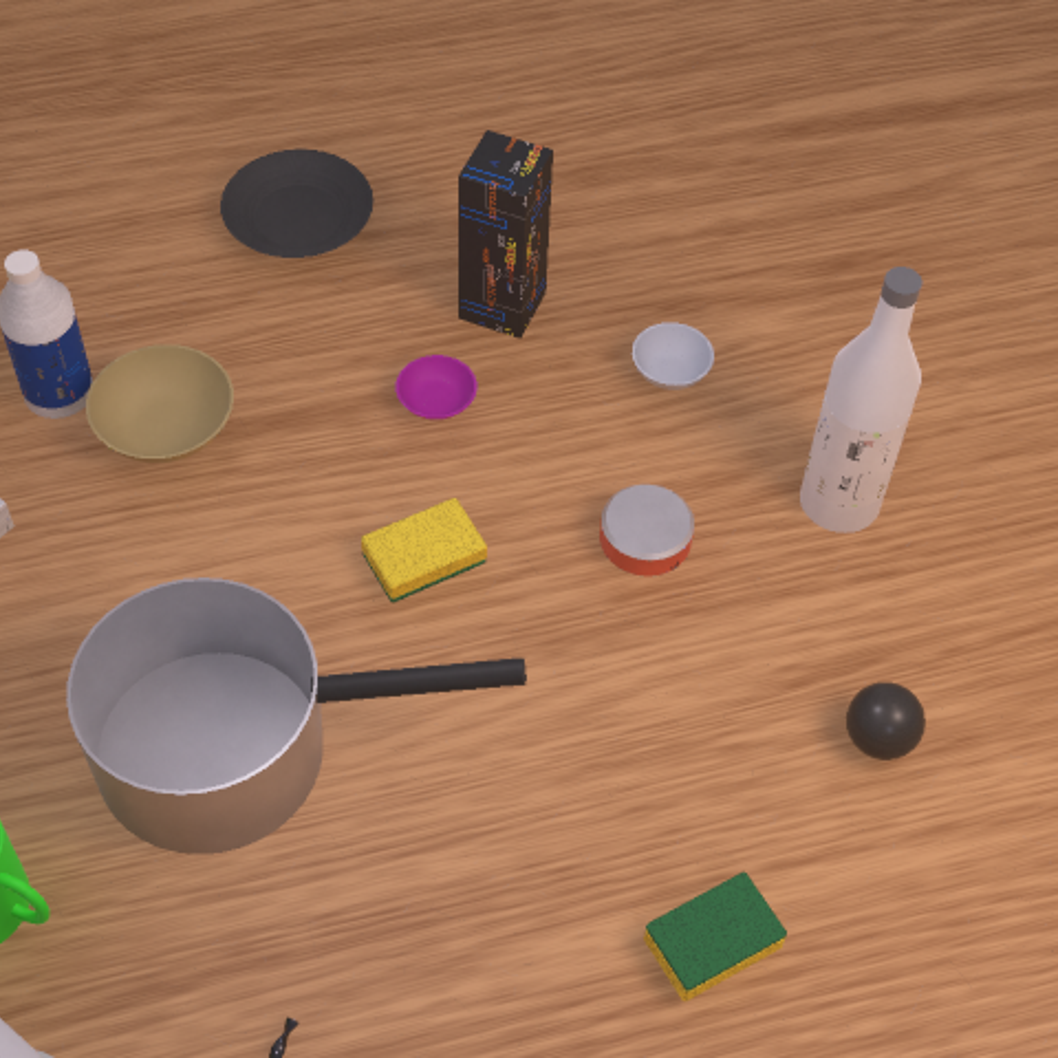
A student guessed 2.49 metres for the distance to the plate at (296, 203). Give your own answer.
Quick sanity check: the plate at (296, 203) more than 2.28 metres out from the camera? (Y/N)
N.

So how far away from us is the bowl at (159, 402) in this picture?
The bowl at (159, 402) sits about 1.75 metres away.

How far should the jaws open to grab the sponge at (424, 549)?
Around 0.07 metres across.

